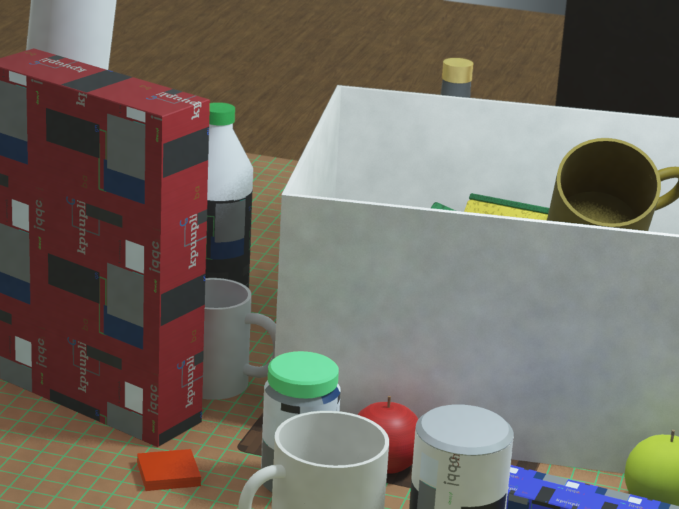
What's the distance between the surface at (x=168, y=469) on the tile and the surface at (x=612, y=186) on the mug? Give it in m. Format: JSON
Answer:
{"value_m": 0.46}
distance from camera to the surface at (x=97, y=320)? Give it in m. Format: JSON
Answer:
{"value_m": 1.49}
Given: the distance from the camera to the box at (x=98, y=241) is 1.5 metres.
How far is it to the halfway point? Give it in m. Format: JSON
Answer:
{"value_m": 0.75}
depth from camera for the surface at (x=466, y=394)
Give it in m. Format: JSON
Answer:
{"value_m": 1.53}
